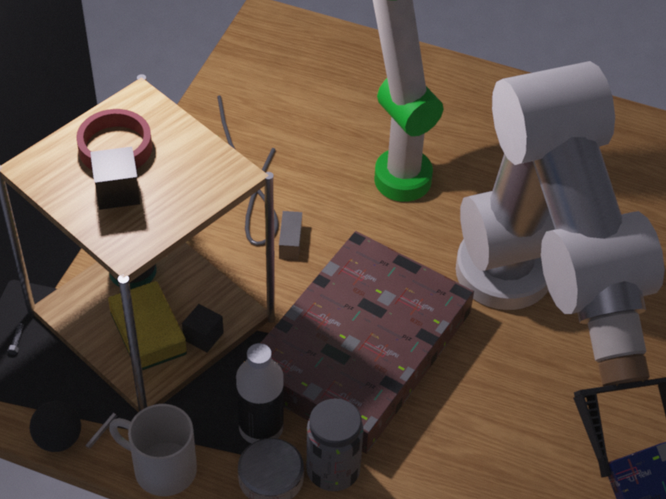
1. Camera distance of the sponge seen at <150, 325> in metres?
Its depth is about 1.89 meters.
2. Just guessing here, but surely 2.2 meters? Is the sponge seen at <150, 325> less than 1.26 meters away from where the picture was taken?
No
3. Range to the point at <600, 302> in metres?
The camera is 1.69 meters from the point at <600, 302>.
